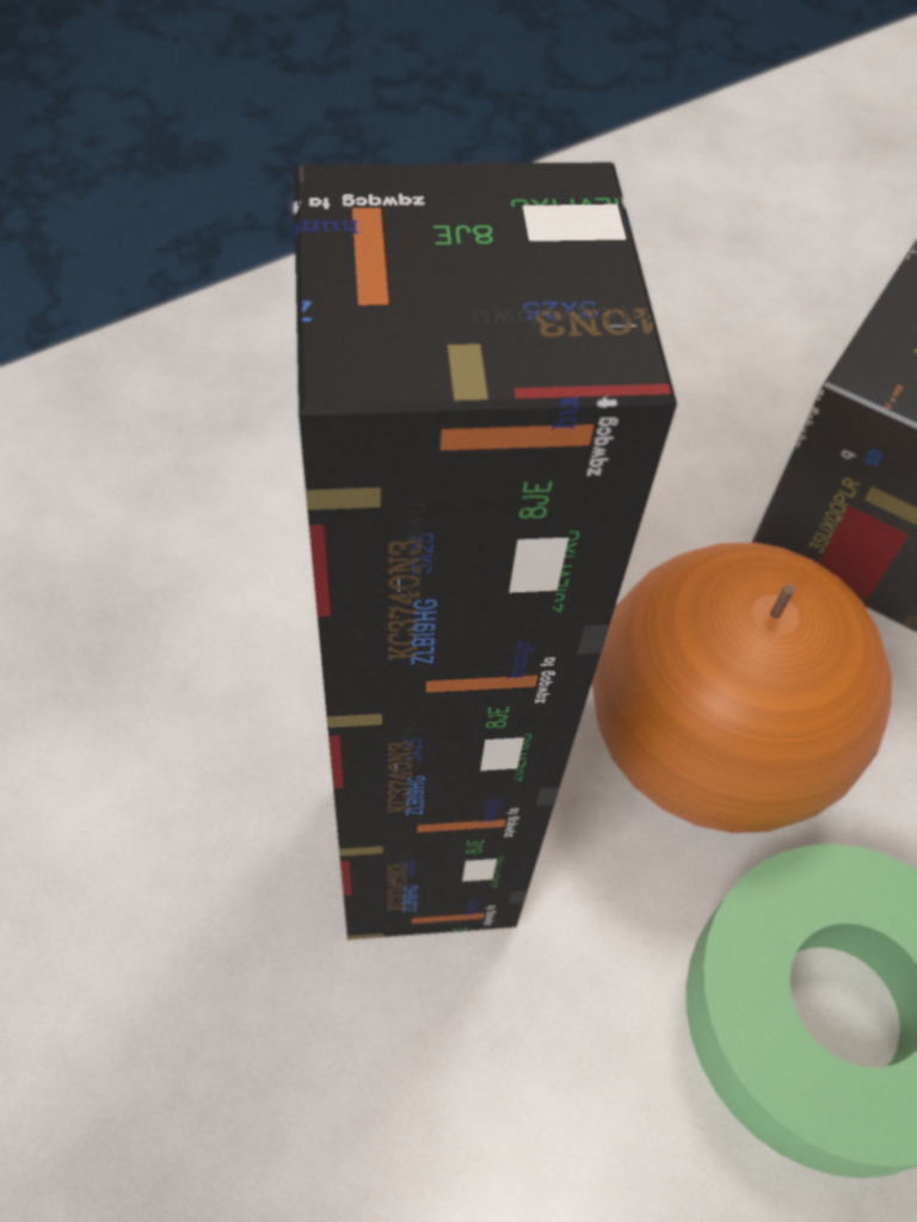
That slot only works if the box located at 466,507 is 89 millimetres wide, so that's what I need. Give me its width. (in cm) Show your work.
Depth: about 14.4 cm
Opposite edges: (310, 553), (638, 530)
Span in the image = sqrt((638 - 310)^2 + (553 - 530)^2) = 329 px
Focal length: about 1140 px
True span = depth * span in the image / focal length = 14.4 * 329 / 1140 = 4.2 cm
